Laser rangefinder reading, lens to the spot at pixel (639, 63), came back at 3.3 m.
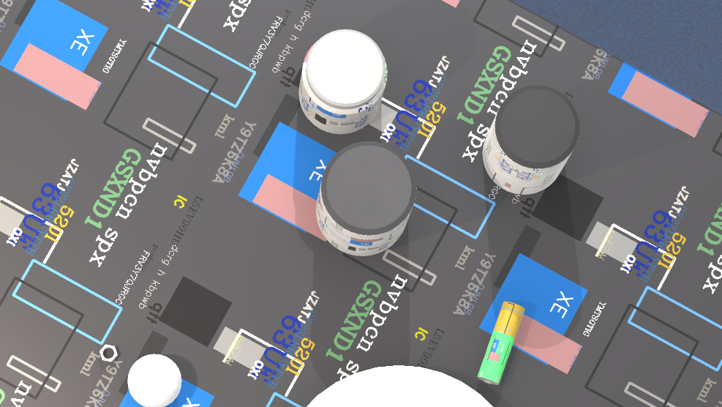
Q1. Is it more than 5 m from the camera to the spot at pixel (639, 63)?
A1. no

